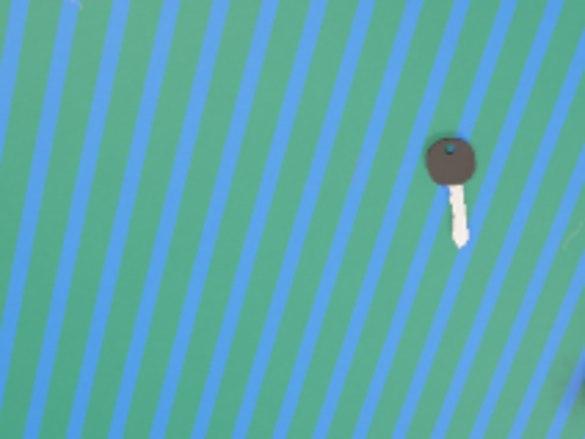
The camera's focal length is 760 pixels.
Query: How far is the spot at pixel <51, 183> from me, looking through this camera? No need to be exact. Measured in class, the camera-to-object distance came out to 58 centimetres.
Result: 58 centimetres
